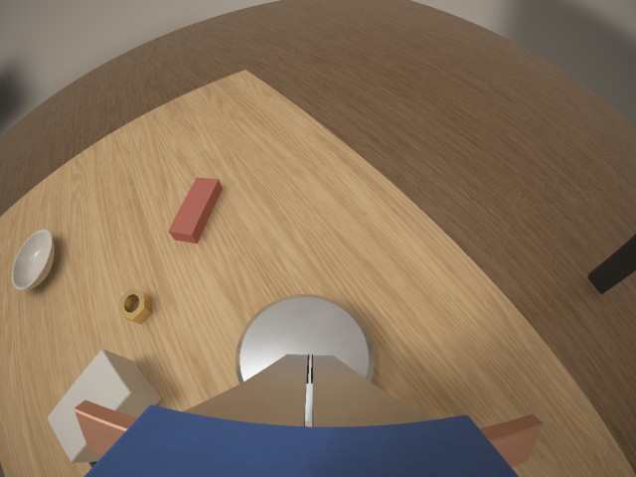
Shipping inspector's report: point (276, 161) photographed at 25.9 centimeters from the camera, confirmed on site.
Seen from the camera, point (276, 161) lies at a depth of 25.9 centimeters.
